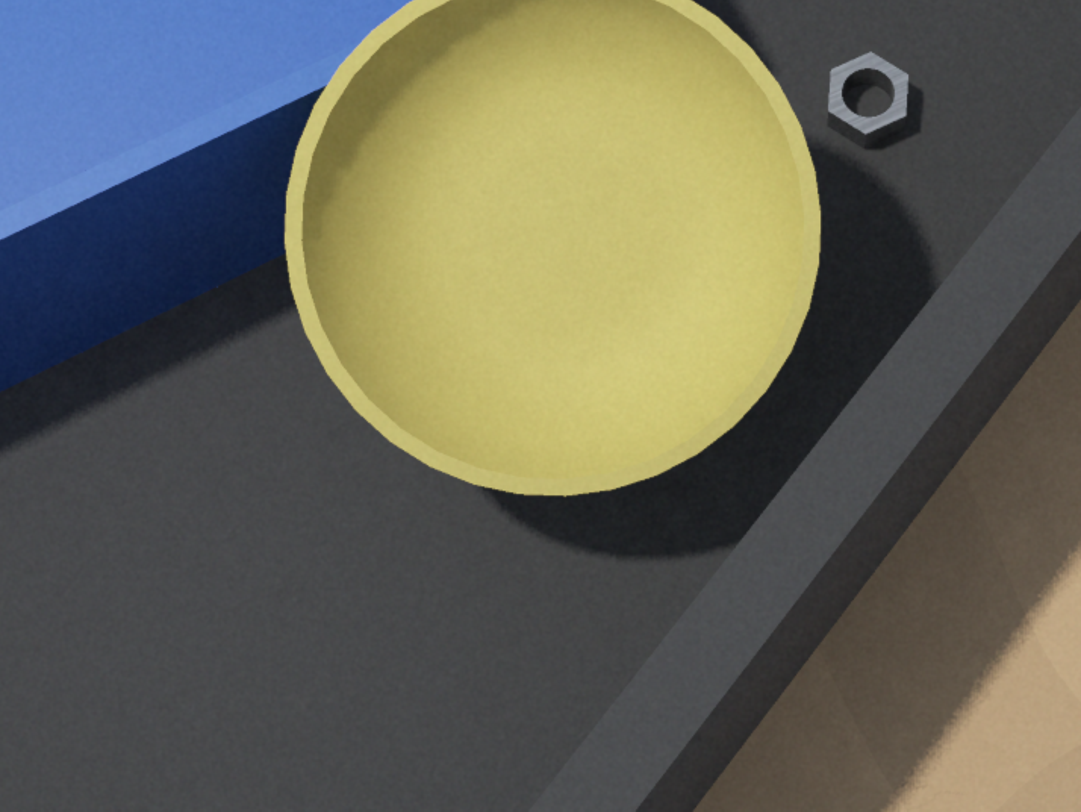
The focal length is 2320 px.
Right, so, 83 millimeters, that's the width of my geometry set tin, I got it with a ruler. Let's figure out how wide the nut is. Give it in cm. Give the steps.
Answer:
Distance from the camera: about 47.7 cm
Opposite edges: (830, 97), (906, 102)
Size in pixels = sqrt((906 - 830)^2 + (102 - 97)^2) = 76 px
Actual size = distance from the camera * size in pixels / focal length = 47.7 * 76 / 2320 = 1.6 cm
